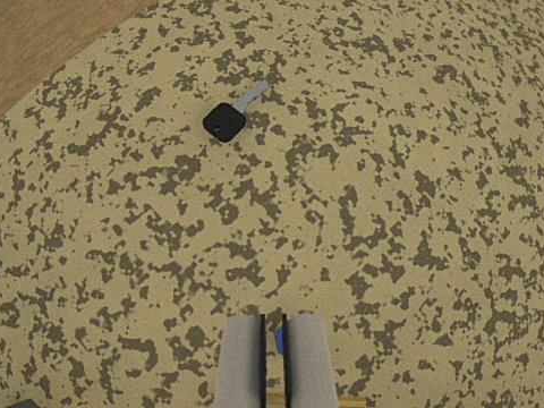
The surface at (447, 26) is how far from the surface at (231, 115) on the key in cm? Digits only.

21.9

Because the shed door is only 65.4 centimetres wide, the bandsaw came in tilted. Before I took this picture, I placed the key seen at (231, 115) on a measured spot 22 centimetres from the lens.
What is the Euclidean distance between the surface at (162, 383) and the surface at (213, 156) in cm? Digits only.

13.7

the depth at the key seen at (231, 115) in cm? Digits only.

22

